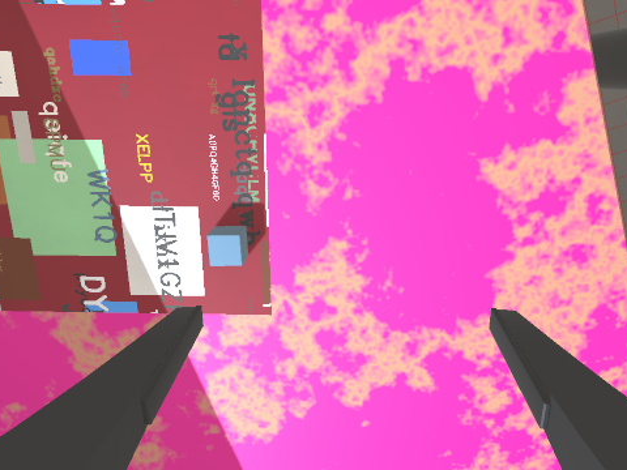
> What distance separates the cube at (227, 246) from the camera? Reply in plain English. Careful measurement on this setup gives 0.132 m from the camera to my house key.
Relative to the camera, the cube at (227, 246) sits at a depth of 0.346 m.
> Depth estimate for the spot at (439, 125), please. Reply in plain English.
Measured from the camera, the spot at (439, 125) is 0.335 m away.
